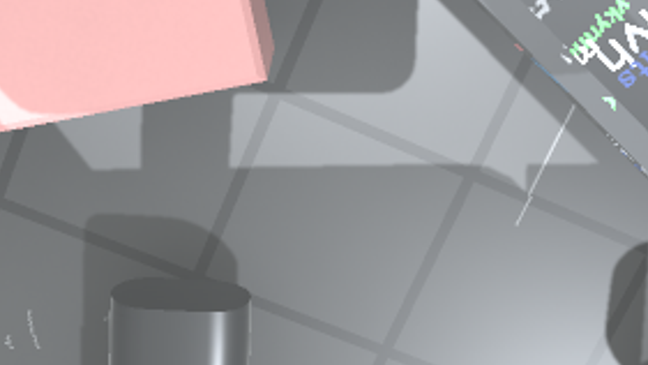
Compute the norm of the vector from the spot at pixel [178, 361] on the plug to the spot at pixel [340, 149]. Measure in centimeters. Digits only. 4.6
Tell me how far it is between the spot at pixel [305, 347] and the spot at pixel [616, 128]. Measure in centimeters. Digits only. 7.6
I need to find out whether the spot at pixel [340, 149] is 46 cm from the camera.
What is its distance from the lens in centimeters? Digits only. 18.4
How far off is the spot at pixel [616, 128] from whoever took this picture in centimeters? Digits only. 14.9
